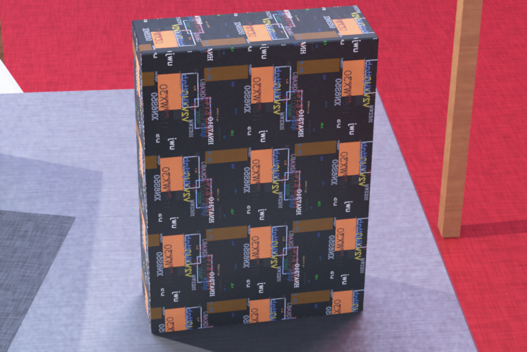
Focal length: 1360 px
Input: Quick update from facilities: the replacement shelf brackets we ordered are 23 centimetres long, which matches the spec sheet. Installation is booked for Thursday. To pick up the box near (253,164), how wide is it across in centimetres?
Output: 15.9 cm
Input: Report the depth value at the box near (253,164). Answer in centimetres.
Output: 91.1 cm
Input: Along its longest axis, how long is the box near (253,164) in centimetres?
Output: 22.3 cm
